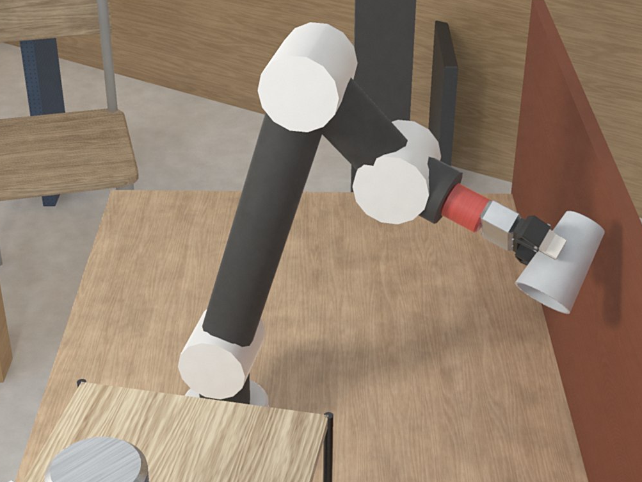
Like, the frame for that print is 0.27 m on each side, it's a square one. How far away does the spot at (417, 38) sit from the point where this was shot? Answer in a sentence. The camera is separated from the spot at (417, 38) by 3.77 m.
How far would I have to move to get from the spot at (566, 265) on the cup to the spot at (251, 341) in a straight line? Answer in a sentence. The vector from the spot at (566, 265) on the cup to the spot at (251, 341) has a length of 0.43 m.
